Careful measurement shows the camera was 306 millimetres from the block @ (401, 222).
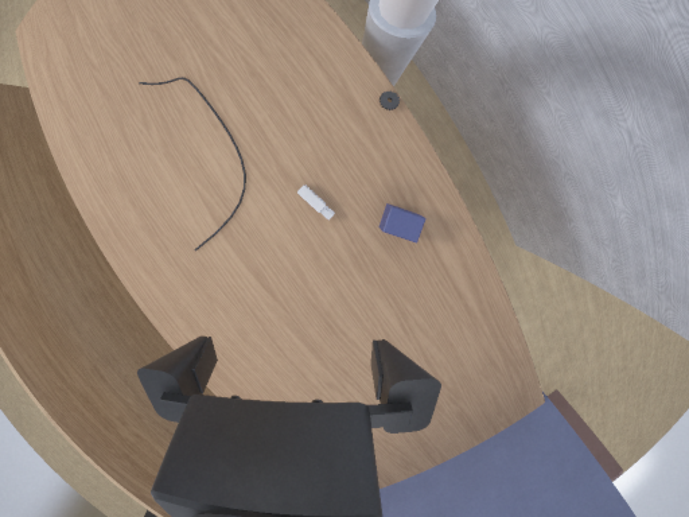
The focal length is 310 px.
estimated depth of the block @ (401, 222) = 306 millimetres
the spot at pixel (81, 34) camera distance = 247 millimetres
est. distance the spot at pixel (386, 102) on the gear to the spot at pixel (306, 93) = 88 millimetres
